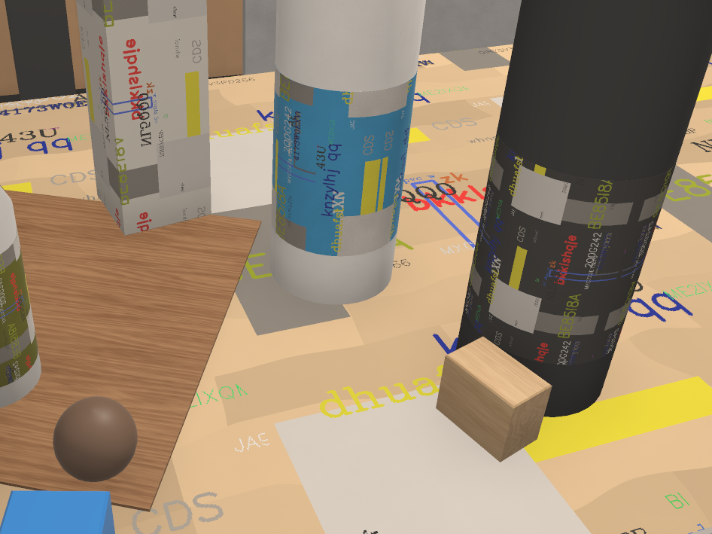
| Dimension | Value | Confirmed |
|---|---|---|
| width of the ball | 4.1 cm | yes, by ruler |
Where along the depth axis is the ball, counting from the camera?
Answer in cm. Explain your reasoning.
Actual span: about 4.1 cm (as stated)
Endpoints: (64, 469), (125, 409)
Apparent span = sqrt((125 - 64)^2 + (469 - 409)^2) = 86 px
Focal length: about 810 px
Depth = focal length * actual span / apparent span = 810 * 4.1 / 86 = 38.6 cm
